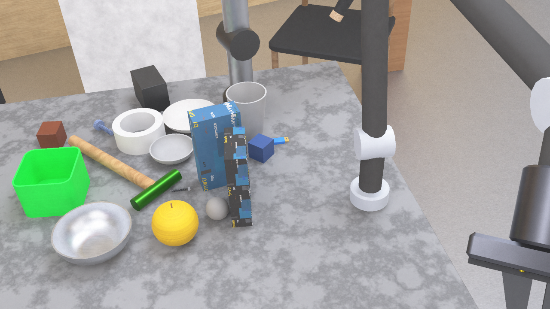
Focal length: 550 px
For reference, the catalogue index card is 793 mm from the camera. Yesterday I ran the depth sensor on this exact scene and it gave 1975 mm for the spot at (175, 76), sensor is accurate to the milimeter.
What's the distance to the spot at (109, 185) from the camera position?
840 mm
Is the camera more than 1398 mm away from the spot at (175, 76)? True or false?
True
